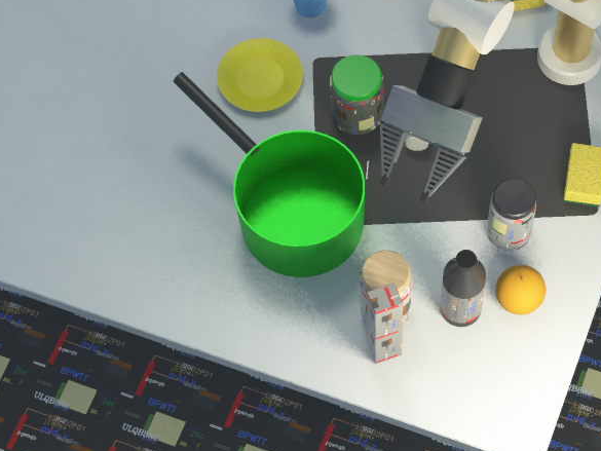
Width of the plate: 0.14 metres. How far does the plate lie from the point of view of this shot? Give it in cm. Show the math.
Real size = 14.0 cm (from the question)
Opposite edges: (217, 74), (302, 74)
Size in the image = 302 − 217 = 85 px
Focal length ≈ 1620 px
Depth = focal length × real size / size in the image = 1620 × 14.0 / 85 = 266.8 cm
